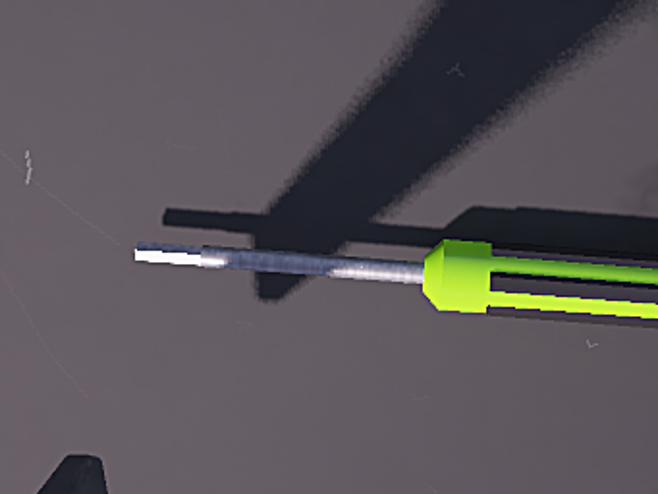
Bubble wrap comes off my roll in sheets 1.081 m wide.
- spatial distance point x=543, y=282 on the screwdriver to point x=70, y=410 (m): 0.087
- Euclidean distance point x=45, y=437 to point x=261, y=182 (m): 0.064
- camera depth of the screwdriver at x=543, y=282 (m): 0.146
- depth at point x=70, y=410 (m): 0.18
